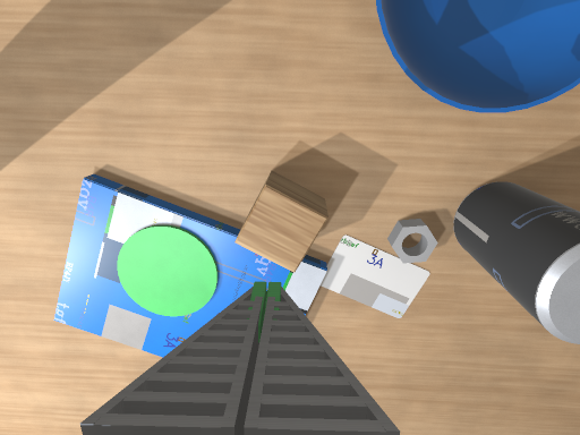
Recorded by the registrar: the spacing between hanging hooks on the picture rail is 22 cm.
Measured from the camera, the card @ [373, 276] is 32.3 cm away.
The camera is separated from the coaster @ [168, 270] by 30.8 cm.
